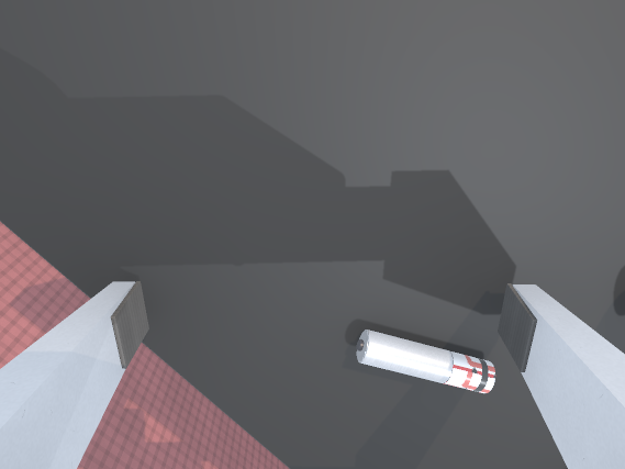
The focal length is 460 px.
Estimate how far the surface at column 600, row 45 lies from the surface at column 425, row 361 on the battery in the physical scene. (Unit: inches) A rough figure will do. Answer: 4
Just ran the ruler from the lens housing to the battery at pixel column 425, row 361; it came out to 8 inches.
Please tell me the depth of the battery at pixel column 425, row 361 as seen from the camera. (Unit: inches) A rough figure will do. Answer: 8
